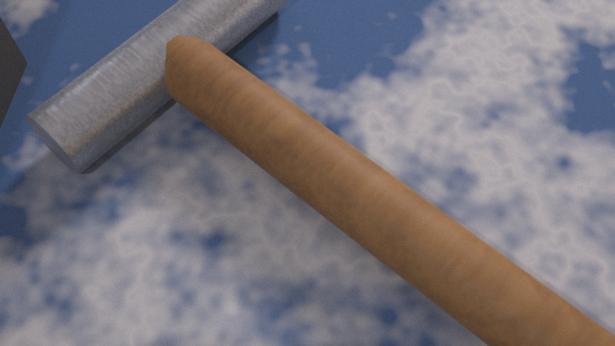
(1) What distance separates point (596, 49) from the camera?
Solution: ~264 mm
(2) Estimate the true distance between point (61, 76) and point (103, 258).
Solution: ~83 mm
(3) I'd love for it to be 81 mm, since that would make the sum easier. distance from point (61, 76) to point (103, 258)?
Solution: ~83 mm
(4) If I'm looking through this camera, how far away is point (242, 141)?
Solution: ~221 mm
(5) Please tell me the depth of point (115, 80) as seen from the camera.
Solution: ~224 mm
